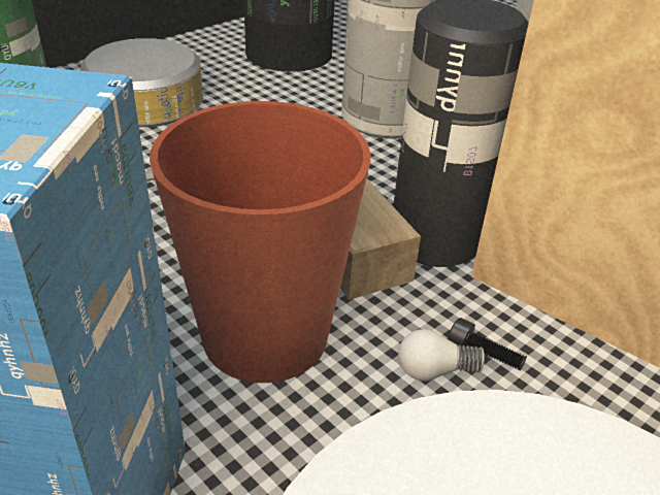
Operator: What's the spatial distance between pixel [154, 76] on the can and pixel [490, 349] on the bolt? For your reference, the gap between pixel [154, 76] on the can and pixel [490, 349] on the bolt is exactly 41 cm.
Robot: I get 41 cm.
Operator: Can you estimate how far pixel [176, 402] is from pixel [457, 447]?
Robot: Straight line: 15.4 cm.
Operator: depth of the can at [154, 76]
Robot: 65.1 cm from the camera.
